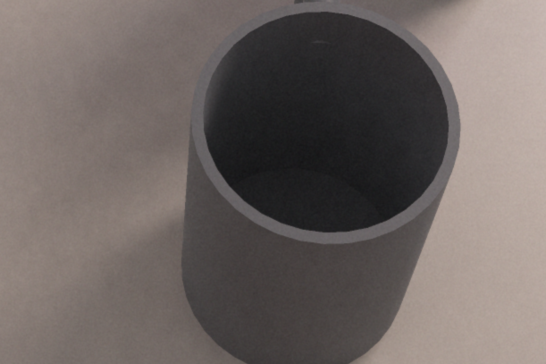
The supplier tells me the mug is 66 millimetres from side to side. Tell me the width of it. 66 millimetres
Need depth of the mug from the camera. around 554 millimetres
